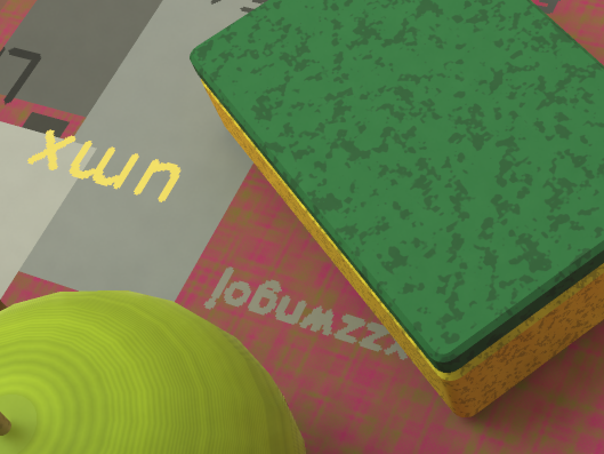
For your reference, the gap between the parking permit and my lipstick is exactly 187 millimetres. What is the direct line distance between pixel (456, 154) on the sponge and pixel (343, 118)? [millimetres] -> 25
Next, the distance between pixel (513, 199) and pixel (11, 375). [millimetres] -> 91
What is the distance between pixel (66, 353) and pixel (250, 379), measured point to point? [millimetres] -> 28
